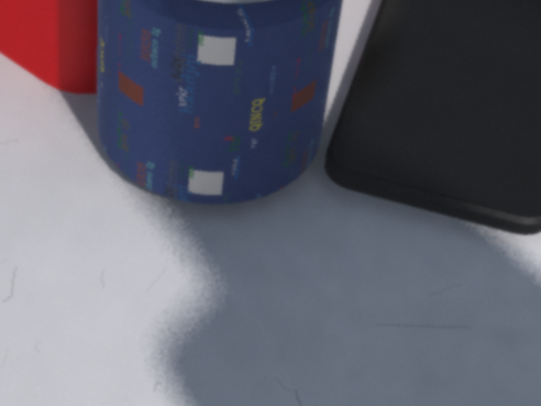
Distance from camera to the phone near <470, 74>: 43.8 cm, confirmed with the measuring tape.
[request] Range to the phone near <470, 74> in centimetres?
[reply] Depth: 43.8 cm.
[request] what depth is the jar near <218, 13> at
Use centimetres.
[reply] The depth is 34.7 cm.
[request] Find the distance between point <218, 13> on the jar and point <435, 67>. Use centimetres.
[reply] I get 11.2 cm.
